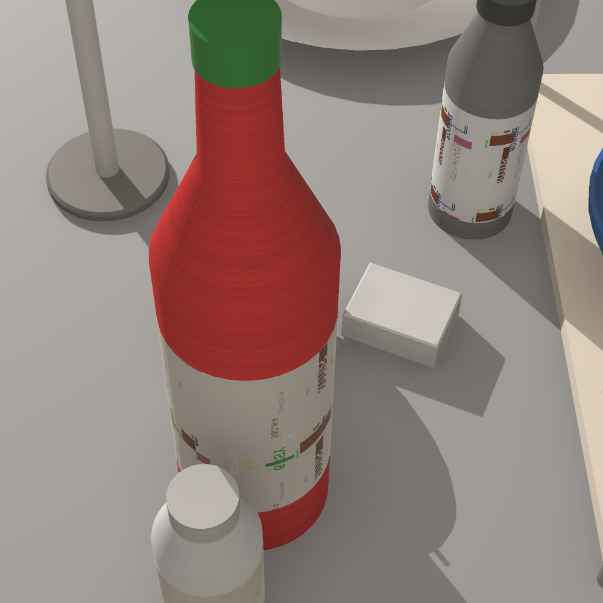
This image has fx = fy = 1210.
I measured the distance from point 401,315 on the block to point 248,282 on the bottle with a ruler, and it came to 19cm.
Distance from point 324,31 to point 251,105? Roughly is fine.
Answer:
36cm
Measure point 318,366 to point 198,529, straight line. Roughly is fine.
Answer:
7cm
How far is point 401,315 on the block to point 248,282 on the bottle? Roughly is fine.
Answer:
19cm
